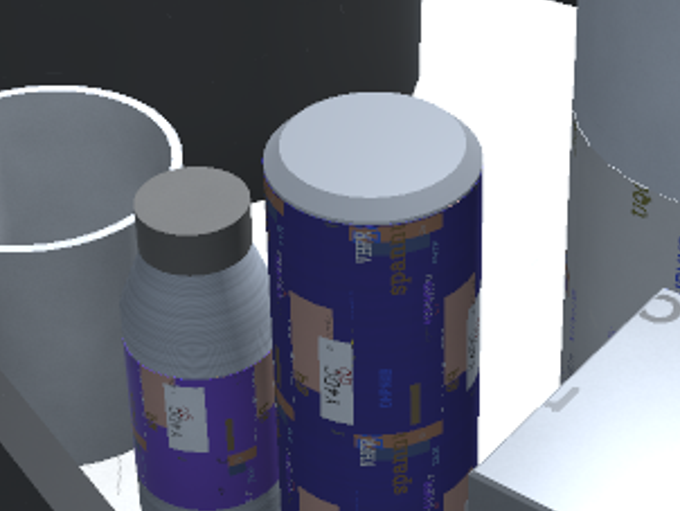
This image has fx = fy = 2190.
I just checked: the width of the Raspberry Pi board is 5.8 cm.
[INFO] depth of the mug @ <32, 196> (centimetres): 67.1
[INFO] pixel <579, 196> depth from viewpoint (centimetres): 49.9
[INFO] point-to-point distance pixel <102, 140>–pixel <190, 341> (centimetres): 11.5
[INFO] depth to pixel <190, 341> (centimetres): 56.1
